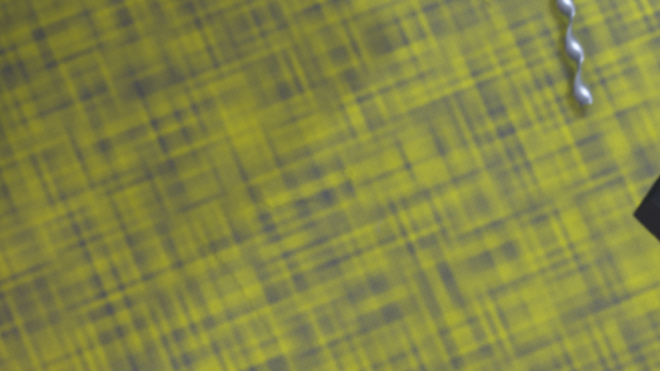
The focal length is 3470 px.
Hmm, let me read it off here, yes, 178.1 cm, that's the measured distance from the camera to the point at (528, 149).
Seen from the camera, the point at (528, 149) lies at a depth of 178.1 cm.
